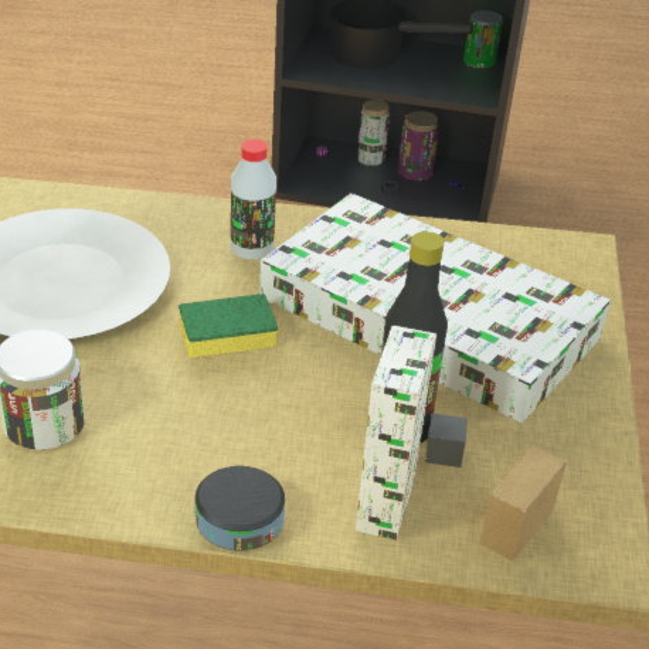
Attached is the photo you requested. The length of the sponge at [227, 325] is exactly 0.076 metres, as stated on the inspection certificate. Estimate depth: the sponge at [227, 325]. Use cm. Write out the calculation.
Actual span ~ 7.6 cm (given)
Edge pixels: (182, 331), (274, 319)
Apparent span = sqrt((274 - 182)**2 + (331 - 319)**2) = 93 px
Focal length ~ 1200 px
Depth = focal length * actual span / apparent span = 1200 * 7.6 / 93 = 98.1 cm
